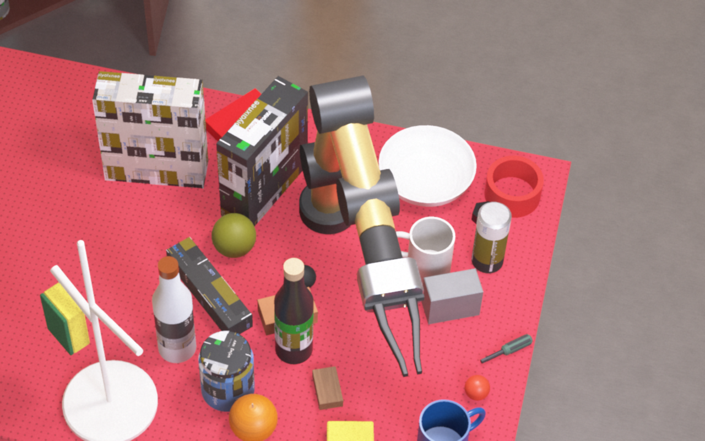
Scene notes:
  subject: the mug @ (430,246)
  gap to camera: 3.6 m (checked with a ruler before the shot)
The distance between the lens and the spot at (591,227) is 4.7 m.
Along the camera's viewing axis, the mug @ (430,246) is 3.6 m out.
